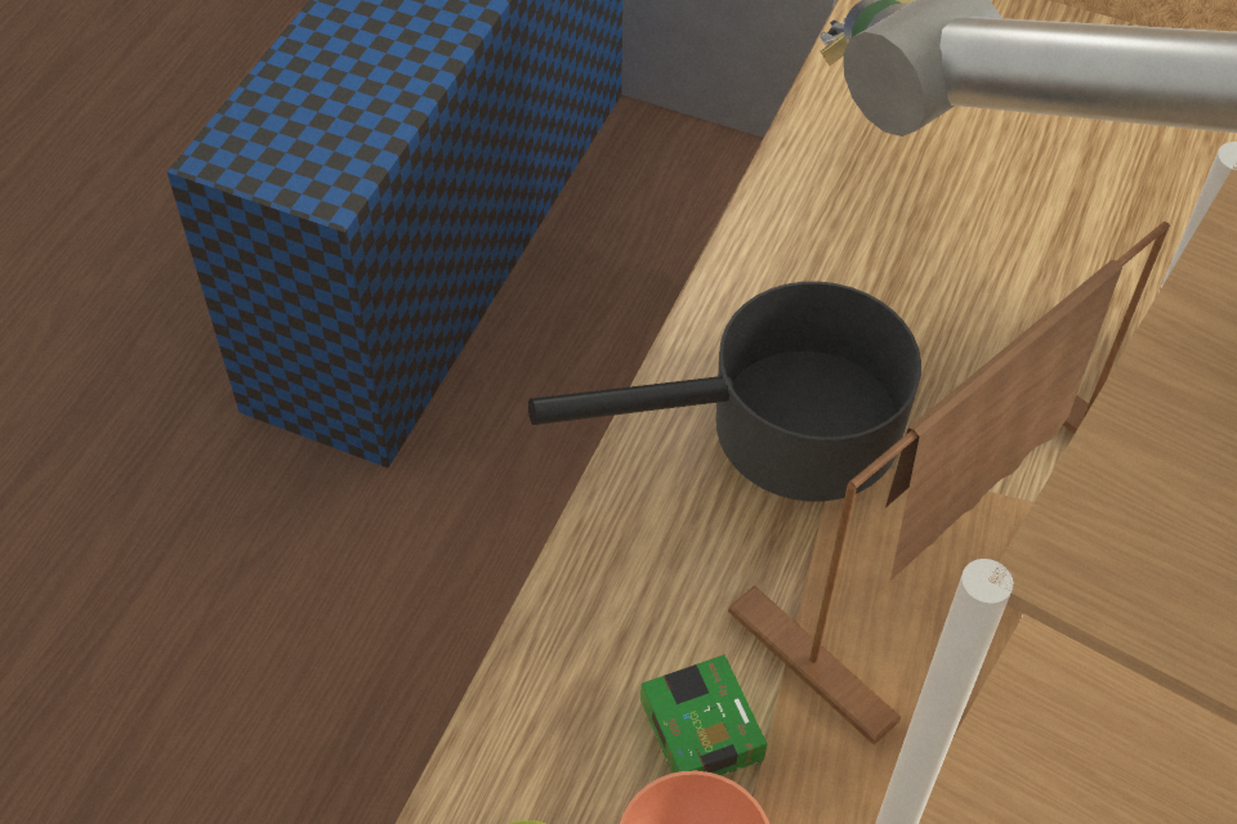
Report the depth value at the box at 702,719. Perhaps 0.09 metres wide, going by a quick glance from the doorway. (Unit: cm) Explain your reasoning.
Actual size ≈ 7.4 cm
Edges: (658, 740), (746, 702)
Apparent size = √((746 − 658)² + (740 − 702)²) = 96 px
Focal length ≈ 1640 px
Depth = focal length × actual size ÷ apparent size = 1640 × 7.4 ÷ 96 = 126.4 cm
